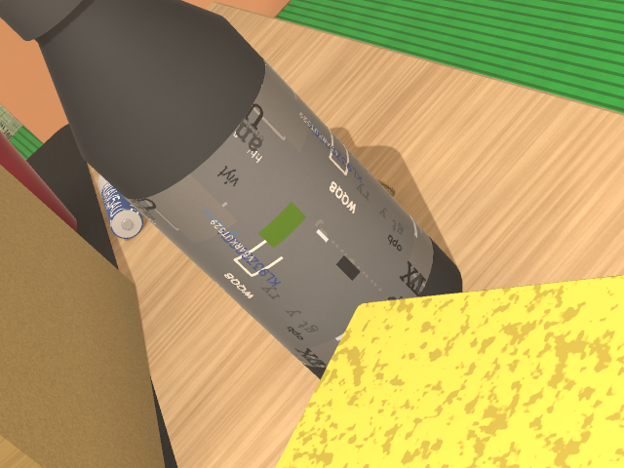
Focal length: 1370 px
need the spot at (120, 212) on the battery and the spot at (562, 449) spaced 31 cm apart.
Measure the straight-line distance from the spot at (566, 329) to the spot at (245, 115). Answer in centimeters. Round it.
Approximately 10 cm.
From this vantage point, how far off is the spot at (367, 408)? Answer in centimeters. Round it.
34 cm or so.
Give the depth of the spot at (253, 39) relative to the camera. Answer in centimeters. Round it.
Roughly 66 cm from the viewpoint.
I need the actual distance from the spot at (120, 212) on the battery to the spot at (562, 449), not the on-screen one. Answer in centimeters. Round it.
Around 34 cm.
